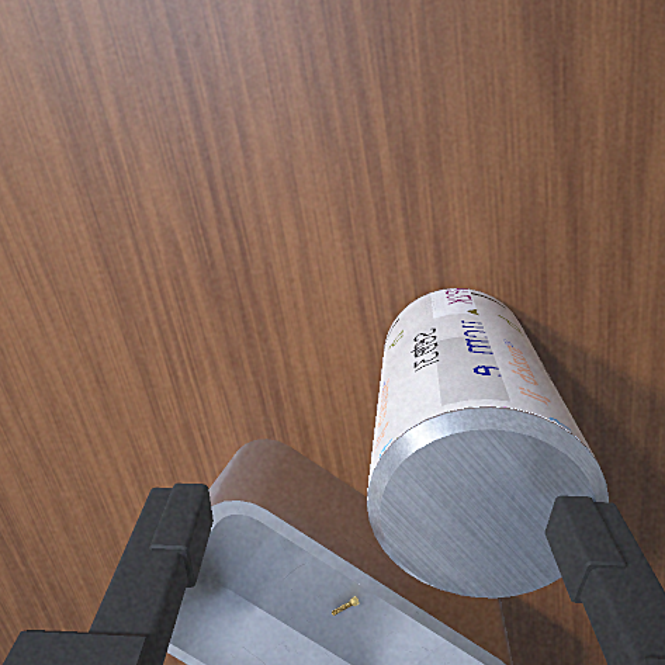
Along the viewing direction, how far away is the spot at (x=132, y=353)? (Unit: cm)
28.3
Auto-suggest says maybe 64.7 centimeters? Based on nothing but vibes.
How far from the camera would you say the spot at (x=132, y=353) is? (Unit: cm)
28.3
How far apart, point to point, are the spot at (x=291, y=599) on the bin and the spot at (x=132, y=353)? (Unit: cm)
18.3
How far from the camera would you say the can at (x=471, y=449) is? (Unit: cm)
13.8
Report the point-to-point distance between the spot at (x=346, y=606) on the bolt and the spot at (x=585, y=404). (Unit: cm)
18.6
